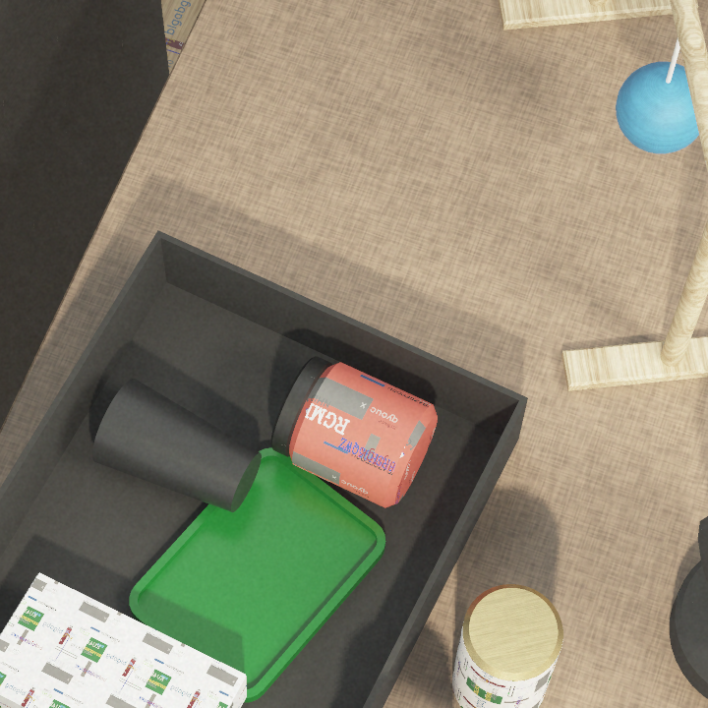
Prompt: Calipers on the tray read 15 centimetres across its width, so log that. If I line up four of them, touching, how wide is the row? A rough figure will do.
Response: 60 centimetres.

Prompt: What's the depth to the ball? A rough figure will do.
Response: 146 centimetres.

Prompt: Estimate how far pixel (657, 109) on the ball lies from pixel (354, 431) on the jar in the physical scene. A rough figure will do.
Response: 31 centimetres.

